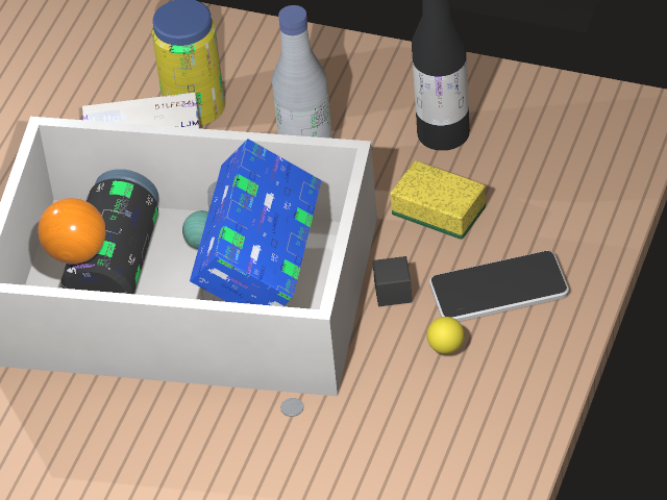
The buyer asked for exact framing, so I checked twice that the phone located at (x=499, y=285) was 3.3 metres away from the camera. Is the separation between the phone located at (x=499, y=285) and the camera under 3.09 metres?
no
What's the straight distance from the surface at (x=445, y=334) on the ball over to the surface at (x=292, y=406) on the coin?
0.19 metres
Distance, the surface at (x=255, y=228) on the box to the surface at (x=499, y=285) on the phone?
I get 0.31 metres.
